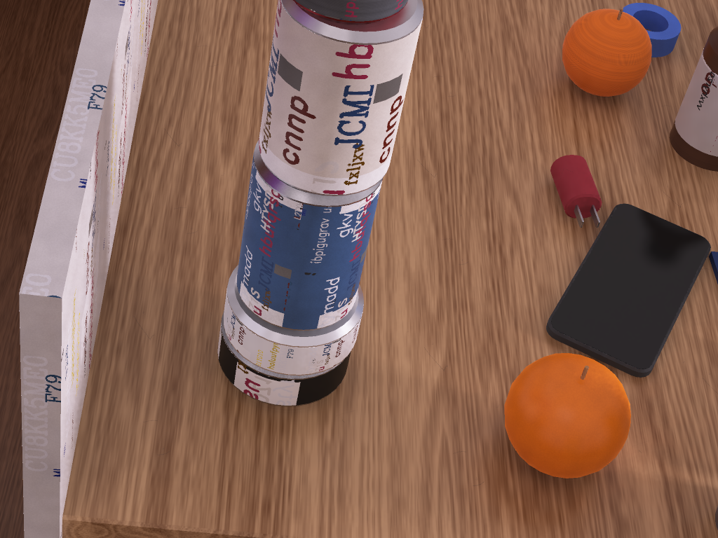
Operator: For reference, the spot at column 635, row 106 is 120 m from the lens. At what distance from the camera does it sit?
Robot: I think there's been a mix-up: it looks like 117.5 centimeters, not 120 m.
